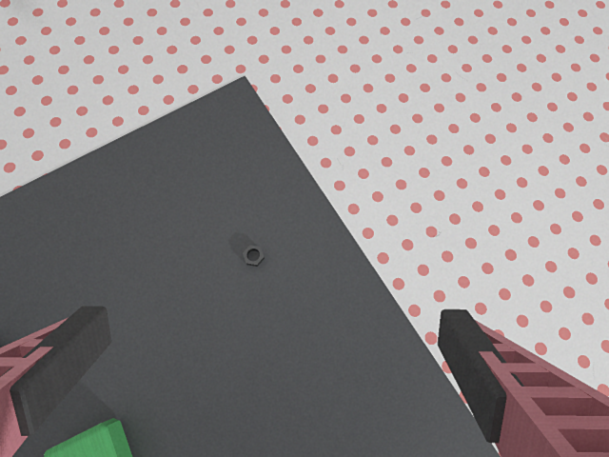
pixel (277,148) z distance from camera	22.9 cm
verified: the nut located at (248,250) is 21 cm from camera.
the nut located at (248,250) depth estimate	21 cm
